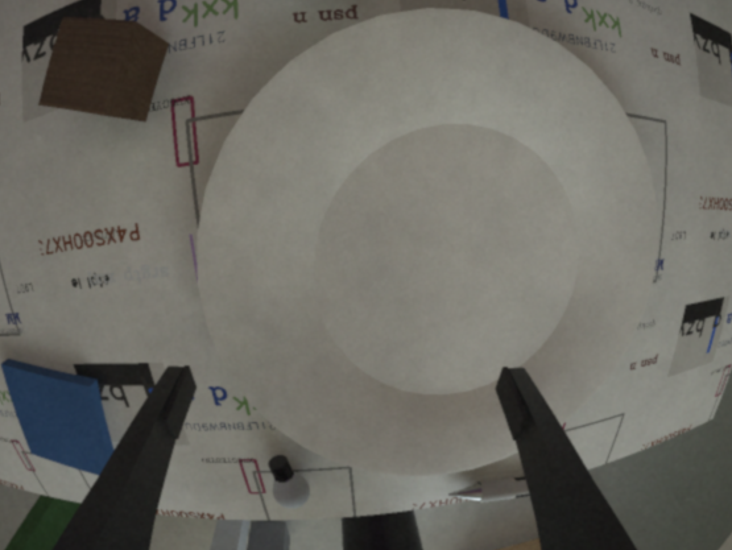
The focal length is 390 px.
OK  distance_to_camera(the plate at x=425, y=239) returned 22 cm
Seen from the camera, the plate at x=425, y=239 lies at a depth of 22 cm.
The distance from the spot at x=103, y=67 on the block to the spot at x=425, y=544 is 257.7 cm.
